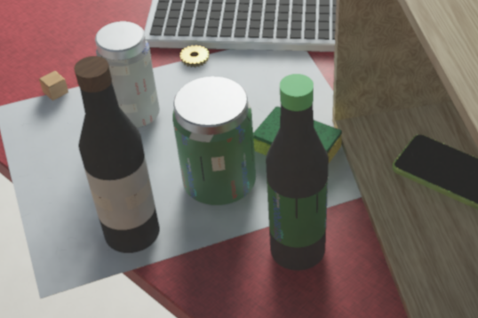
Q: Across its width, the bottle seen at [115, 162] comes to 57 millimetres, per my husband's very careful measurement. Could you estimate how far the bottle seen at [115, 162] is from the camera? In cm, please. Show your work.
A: Actual size ≈ 5.7 cm, as given
Edges: (82, 161), (142, 146)
Apparent size = √((142 − 82)² + (161 − 146)²) = 62 px
Focal length ≈ 810 px
Distance from the camera = focal length × actual size ÷ apparent size = 810 × 5.7 ÷ 62 = 74.5 cm
